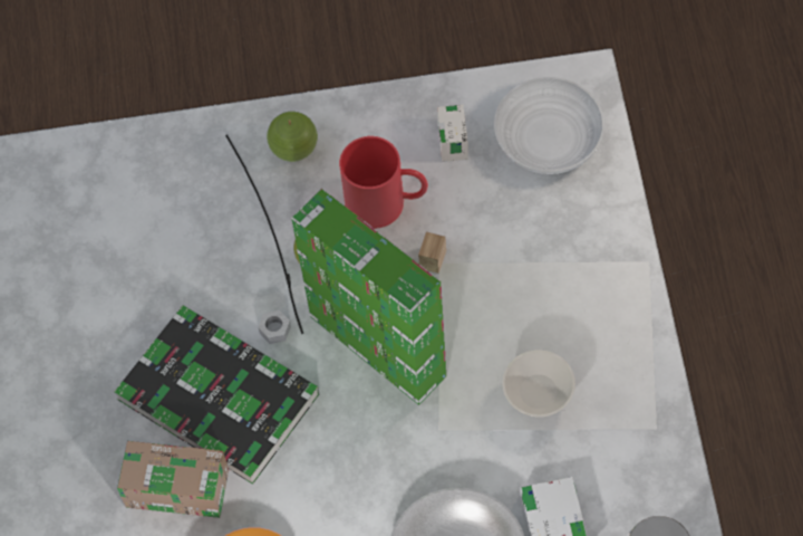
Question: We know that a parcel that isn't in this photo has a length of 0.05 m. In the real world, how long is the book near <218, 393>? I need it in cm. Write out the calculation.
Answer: Distance from the camera ~ 279.6 cm
Opposite edges: (147, 349), (287, 436)
Size in pixels = sqrt((287 - 147)**2 + (436 - 349)**2) = 165 px
Focal length ~ 2070 px
Physical size = distance from the camera * size in pixels / focal length = 279.6 * 165 / 2070 = 22.3 cm
